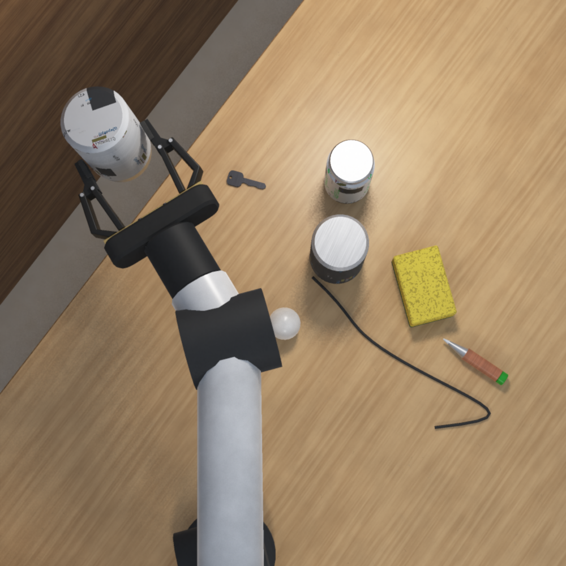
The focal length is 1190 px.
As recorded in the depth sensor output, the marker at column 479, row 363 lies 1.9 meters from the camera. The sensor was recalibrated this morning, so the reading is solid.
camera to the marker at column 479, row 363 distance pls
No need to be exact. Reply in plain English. From what you told me, 1.9 meters.
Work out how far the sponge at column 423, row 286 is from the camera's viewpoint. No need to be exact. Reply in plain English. That's 1.9 meters.
